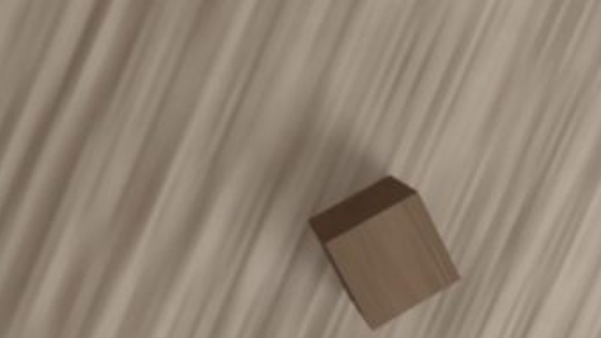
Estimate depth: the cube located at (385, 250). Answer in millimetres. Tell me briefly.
Approximately 215mm.
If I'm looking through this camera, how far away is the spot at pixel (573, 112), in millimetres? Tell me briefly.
I'd say 249mm.
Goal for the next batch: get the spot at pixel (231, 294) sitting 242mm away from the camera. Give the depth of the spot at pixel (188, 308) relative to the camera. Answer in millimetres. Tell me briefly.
239mm.
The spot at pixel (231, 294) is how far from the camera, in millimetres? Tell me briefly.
It's about 240mm away.
